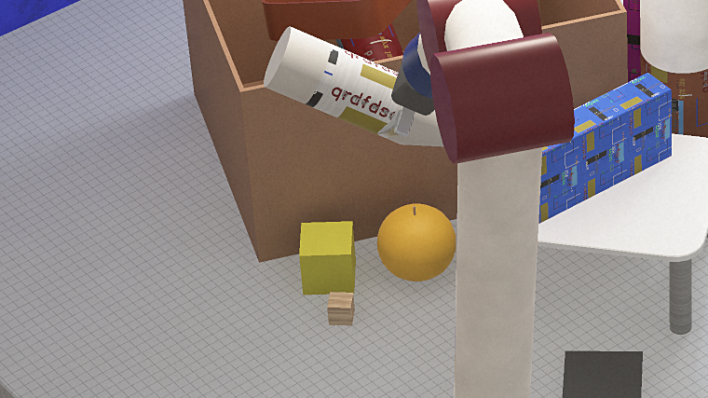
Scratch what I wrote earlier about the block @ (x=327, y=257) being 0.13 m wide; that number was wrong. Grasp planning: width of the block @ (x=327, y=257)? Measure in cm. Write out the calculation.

Depth ≈ 327.9 cm
Endpoints: (299, 259), (355, 257)
Apparent size = √((355 − 299)² + (259 − 257)²) = 56 px
Focal length ≈ 3270 px
Actual size = depth × apparent size ÷ focal length = 327.9 × 56 ÷ 3270 = 5.6 cm
